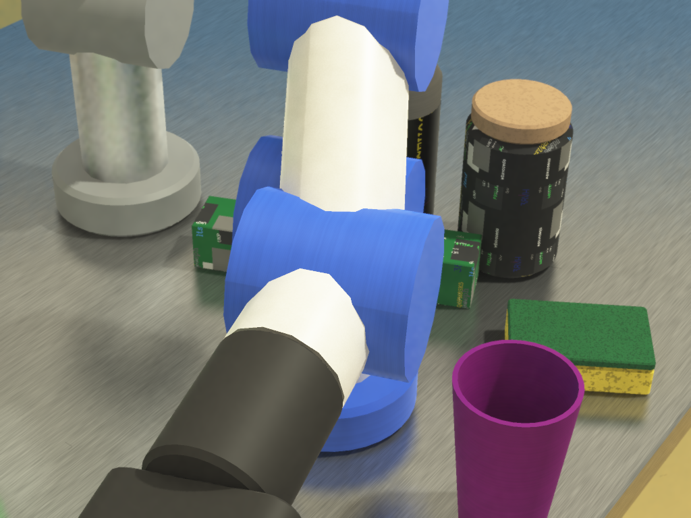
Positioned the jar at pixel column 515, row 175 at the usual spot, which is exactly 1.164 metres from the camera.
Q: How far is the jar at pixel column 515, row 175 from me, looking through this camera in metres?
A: 1.164 metres.
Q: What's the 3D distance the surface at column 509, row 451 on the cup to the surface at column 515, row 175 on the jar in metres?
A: 0.346 metres.
